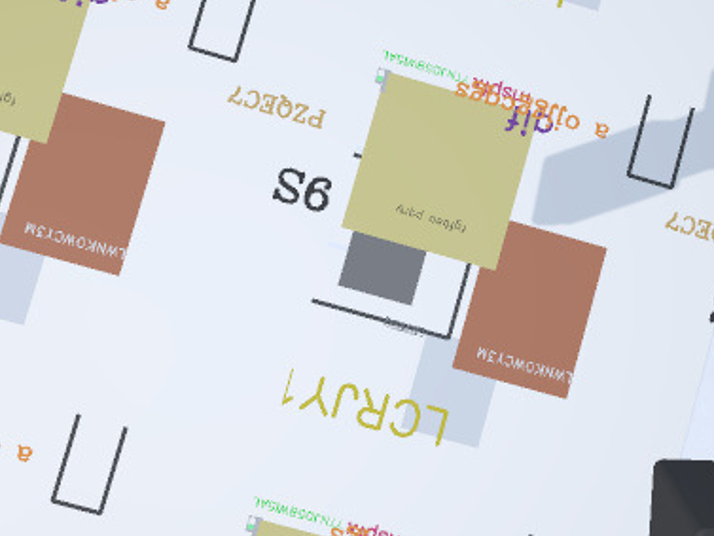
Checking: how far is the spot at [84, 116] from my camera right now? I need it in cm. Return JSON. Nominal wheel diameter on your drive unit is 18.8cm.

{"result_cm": 20.8}

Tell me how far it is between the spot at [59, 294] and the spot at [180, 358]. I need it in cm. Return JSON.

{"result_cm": 3.4}

